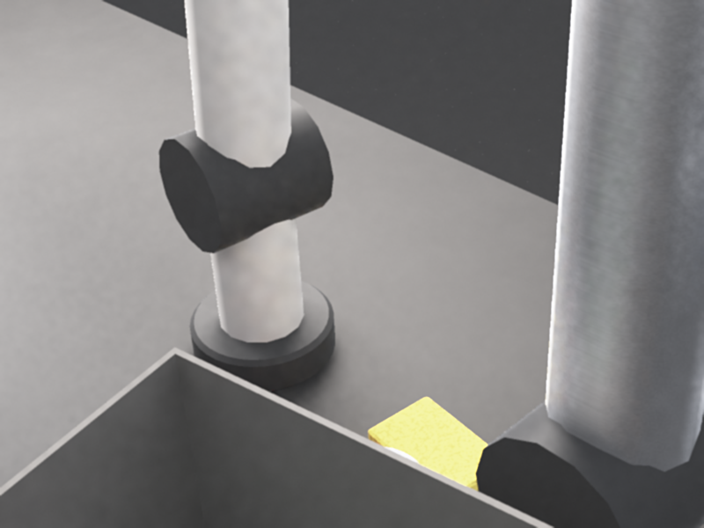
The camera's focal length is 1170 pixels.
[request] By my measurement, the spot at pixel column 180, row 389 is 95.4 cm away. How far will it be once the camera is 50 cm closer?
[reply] 45.4 cm
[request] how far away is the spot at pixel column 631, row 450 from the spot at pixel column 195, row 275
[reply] 80.3 cm
